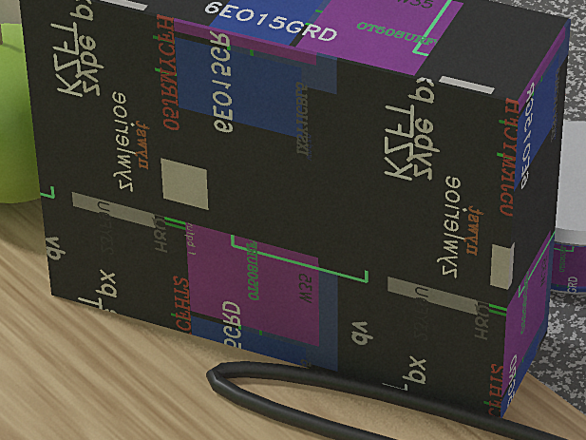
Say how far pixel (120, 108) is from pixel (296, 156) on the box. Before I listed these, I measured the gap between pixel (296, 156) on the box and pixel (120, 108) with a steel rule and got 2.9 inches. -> Straight line: 2.9 inches.
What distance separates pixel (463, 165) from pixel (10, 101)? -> 8.9 inches
